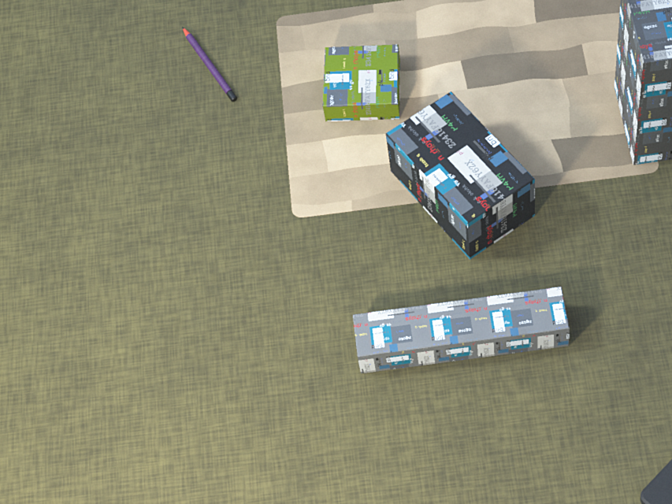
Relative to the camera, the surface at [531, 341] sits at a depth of 149 cm.
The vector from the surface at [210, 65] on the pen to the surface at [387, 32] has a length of 19 cm.
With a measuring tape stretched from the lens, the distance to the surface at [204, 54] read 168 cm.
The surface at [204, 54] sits 168 cm from the camera.
